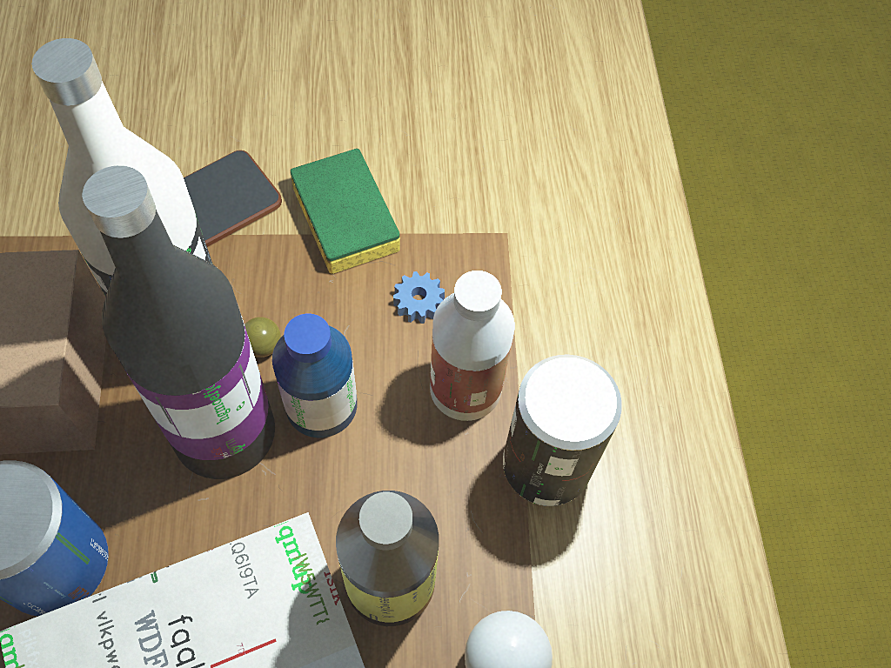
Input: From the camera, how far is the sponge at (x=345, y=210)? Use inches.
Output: 30.8 inches
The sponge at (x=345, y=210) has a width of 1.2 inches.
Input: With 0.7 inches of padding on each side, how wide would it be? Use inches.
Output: 2.6 inches
